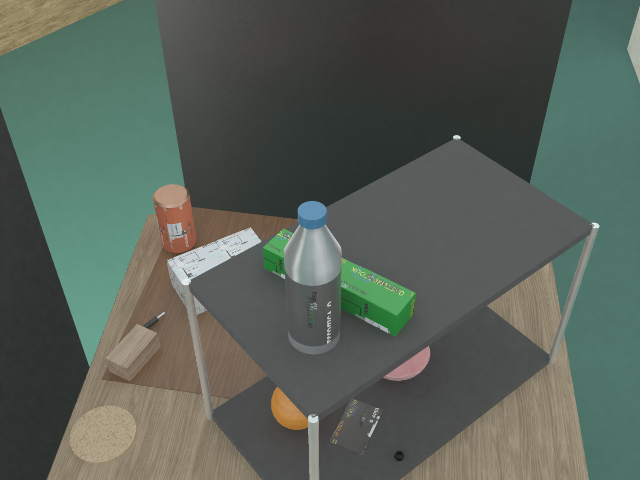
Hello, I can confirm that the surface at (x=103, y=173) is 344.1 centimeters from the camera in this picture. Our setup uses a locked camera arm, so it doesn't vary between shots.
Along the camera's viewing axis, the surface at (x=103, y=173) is 344.1 centimeters out.
